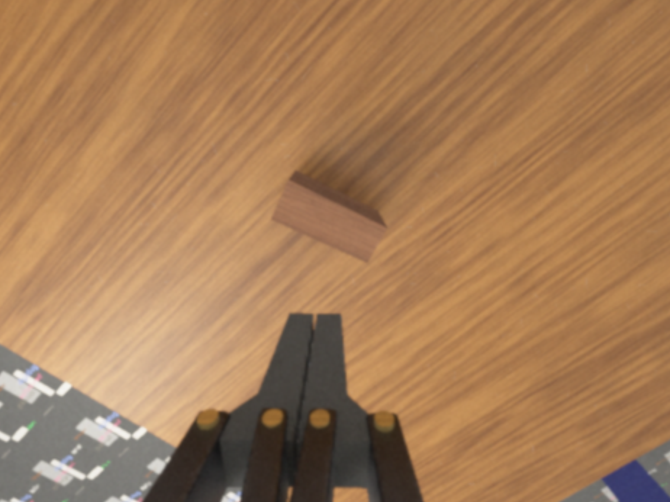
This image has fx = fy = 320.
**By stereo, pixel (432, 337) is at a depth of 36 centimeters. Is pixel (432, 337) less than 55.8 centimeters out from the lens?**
Yes

